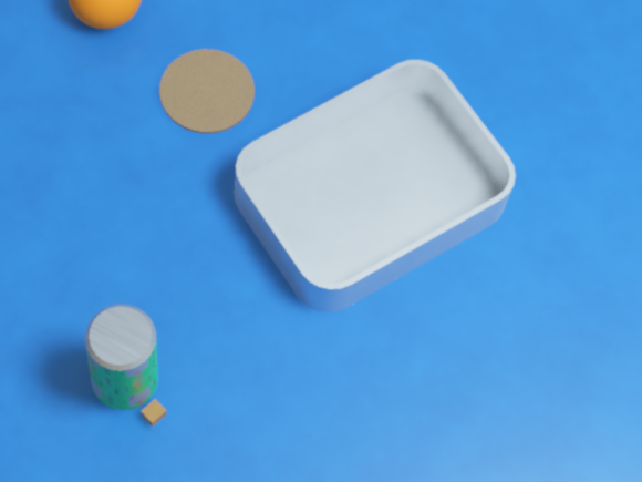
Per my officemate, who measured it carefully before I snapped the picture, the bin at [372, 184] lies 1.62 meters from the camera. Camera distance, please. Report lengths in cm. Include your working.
Distance from the camera ~ 162.0 cm, as given
No estimate is needed, so the answer is 162.0 cm.
